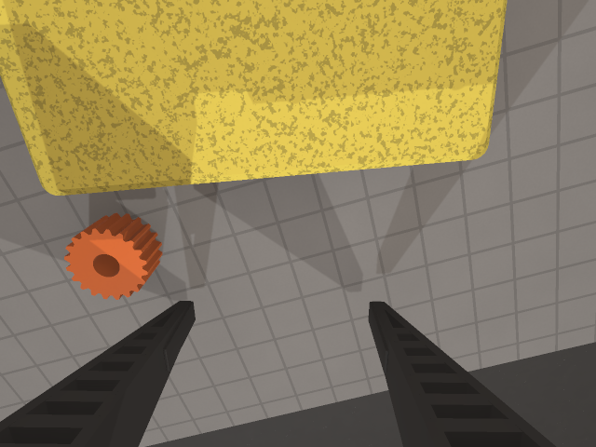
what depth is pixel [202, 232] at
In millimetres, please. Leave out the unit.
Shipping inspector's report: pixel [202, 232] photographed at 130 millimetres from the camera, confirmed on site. 130
